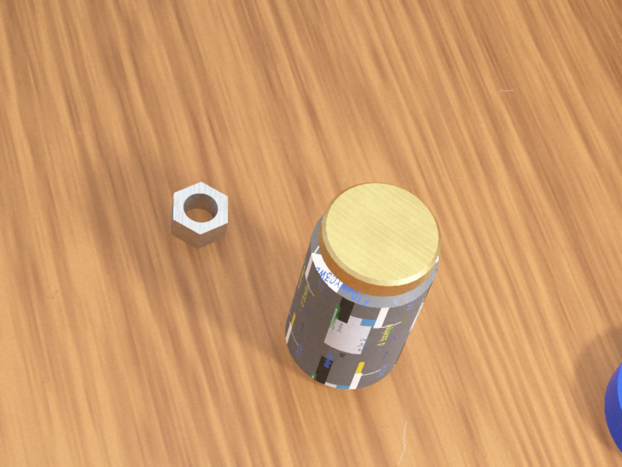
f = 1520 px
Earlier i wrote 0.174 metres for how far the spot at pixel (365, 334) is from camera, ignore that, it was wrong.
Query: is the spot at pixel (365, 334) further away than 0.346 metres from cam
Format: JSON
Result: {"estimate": true}
